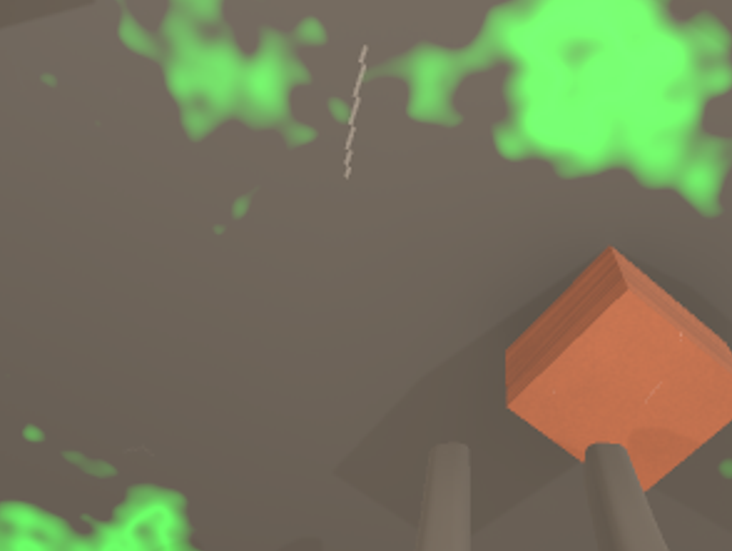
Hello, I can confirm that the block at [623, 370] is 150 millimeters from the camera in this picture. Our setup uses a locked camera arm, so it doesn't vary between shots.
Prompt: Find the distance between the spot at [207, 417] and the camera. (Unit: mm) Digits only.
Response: 207

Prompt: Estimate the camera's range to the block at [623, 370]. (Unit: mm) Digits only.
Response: 150

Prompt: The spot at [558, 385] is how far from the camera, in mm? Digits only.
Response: 154

